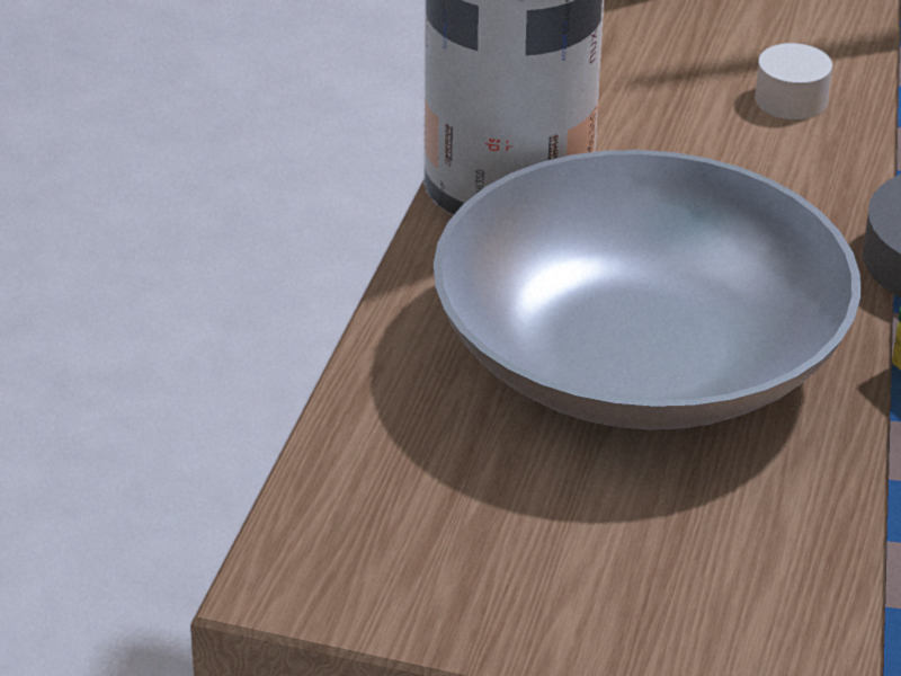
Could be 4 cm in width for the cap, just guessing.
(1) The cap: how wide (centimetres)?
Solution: 3
